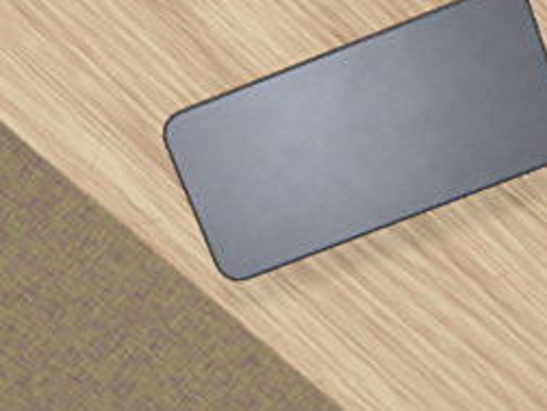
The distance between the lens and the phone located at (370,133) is 30.3 centimetres.
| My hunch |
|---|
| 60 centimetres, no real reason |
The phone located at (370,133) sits 30.3 centimetres from the camera.
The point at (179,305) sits 128.5 centimetres from the camera.
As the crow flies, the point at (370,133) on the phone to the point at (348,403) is 11.6 centimetres.
